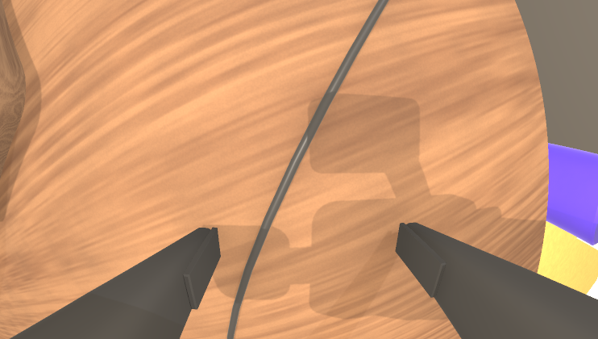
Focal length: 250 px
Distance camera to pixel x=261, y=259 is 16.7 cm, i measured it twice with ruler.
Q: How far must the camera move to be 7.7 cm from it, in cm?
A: 9 cm.
